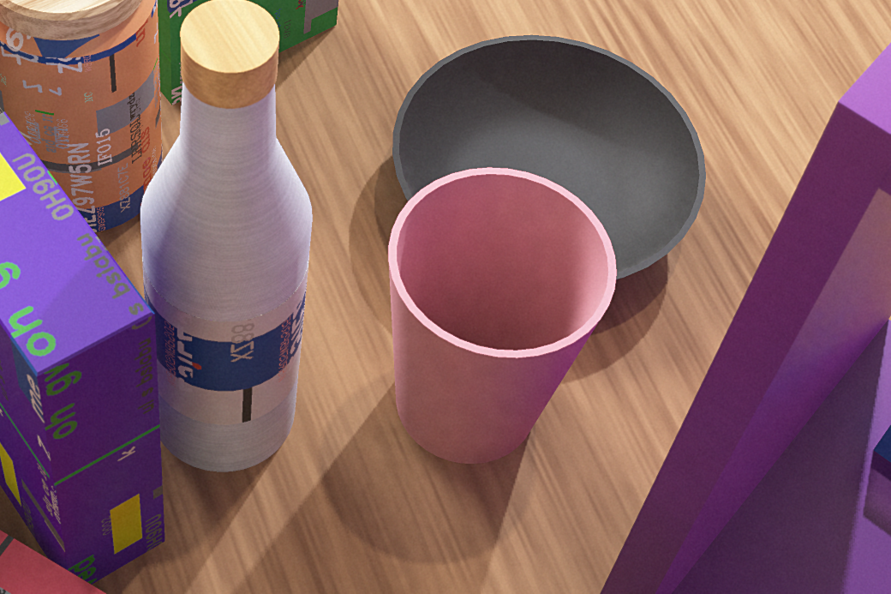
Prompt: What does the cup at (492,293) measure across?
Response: about 7.9cm

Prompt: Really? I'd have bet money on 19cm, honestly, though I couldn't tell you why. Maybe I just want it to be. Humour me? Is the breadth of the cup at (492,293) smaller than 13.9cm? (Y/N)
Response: Y

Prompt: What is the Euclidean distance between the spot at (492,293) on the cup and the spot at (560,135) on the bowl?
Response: about 12.5cm

